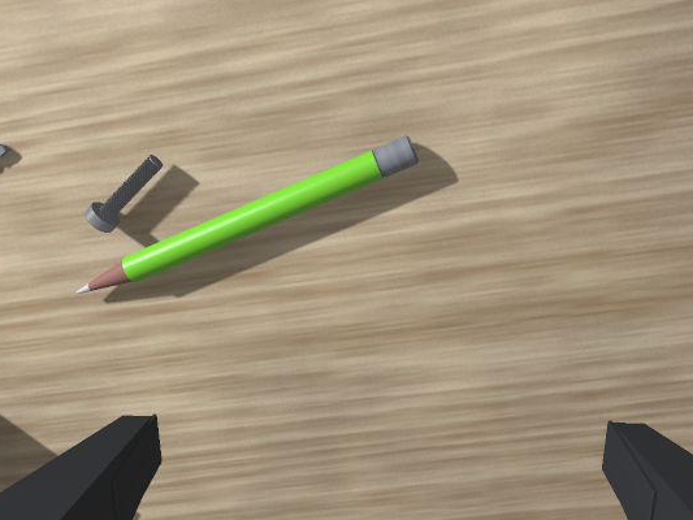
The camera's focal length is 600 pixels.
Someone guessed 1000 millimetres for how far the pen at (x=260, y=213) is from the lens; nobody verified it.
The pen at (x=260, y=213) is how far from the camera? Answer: 207 millimetres
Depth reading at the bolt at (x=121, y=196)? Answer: 209 millimetres
